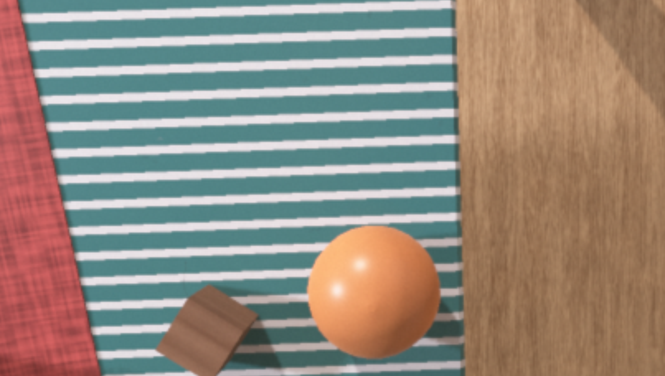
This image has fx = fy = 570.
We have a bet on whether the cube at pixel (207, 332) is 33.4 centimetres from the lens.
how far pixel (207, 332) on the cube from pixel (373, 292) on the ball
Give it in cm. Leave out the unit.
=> 6.2
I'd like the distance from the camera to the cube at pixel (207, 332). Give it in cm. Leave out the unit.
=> 19.2
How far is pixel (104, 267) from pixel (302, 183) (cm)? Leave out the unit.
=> 7.8
